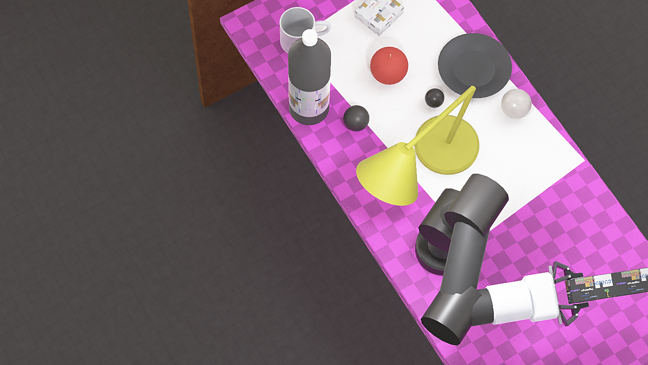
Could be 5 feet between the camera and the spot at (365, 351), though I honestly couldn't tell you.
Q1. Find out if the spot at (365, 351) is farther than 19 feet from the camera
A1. Nope.

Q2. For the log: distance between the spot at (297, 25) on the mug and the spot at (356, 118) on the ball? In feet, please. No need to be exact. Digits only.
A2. 1

